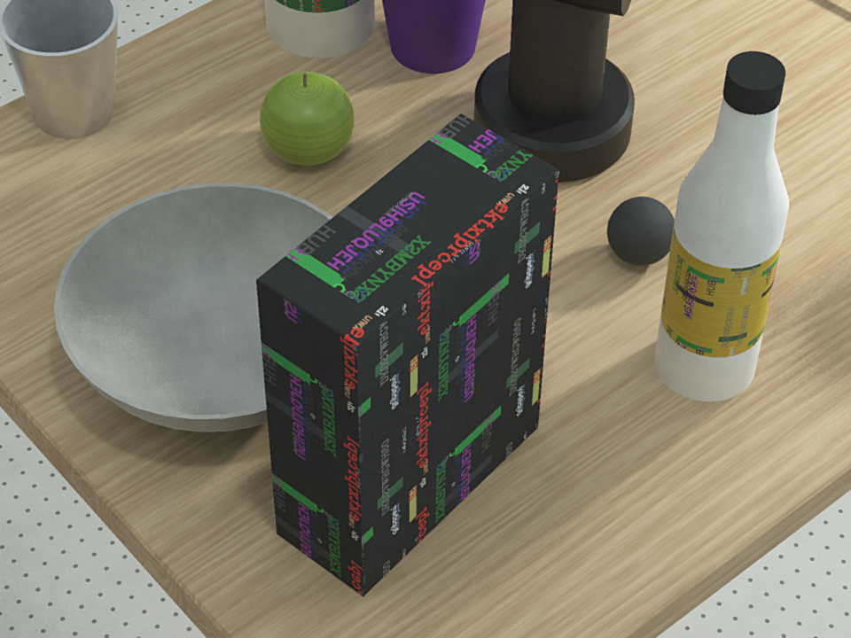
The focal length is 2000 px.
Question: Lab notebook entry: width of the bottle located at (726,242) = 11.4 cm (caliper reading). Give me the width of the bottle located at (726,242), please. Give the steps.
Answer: True size ≈ 11.4 cm, as given
Answer: 11.4 cm
